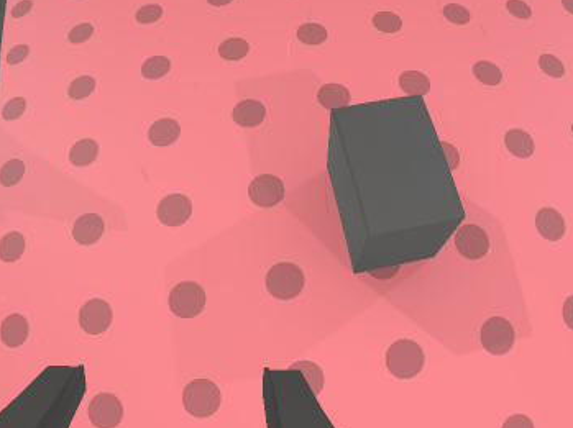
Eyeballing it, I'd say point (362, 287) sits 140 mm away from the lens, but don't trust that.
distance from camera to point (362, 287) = 176 mm
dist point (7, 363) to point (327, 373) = 119 mm
